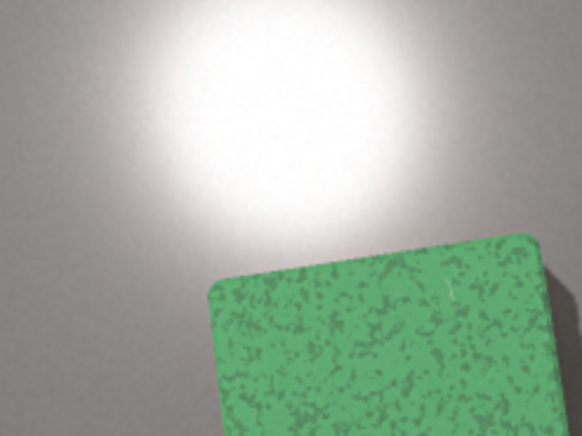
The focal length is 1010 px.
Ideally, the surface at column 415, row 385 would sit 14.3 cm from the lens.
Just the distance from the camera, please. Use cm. about 19.4 cm
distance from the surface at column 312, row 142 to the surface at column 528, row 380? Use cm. about 7.7 cm
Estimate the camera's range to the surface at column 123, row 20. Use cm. about 25 cm
